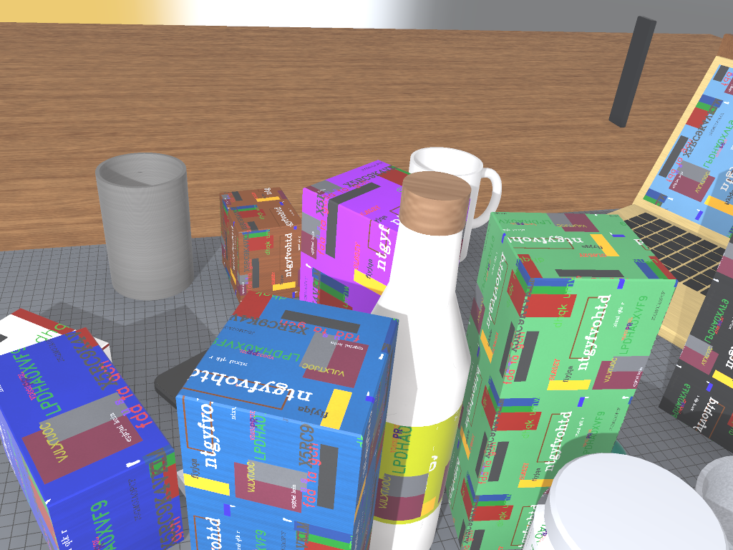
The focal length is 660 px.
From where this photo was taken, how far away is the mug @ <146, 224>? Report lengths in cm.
55.1
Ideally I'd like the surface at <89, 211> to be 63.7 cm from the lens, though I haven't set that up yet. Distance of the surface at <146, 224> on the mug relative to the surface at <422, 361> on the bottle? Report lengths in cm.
33
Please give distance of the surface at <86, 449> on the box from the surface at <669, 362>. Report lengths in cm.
46.9
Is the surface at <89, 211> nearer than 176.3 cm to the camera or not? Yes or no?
No
